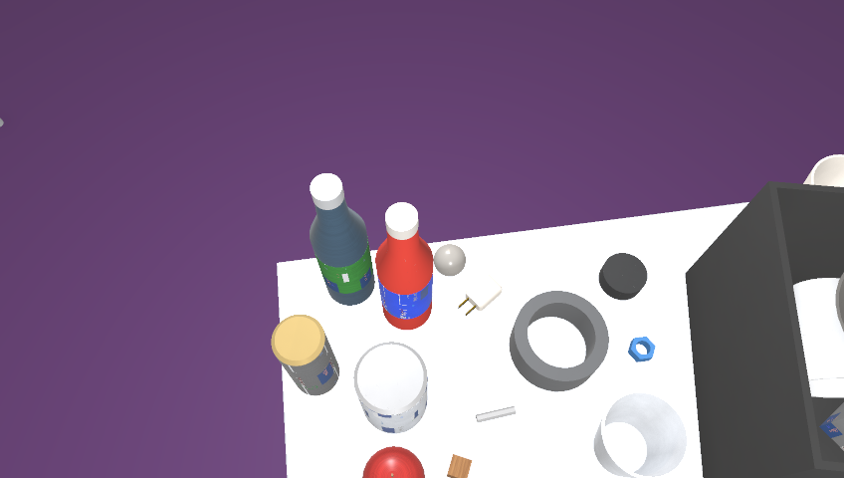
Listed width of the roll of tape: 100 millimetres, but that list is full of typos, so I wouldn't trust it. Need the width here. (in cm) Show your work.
Depth ≈ 72.6 cm
Edge pixels: (515, 319), (602, 363)
Span in the image = √((602 − 515)² + (363 − 319)²) = 97 px
Focal length ≈ 650 px
Physical span = depth × span in the image ÷ focal length = 72.6 × 97 ÷ 650 = 10.8 cm
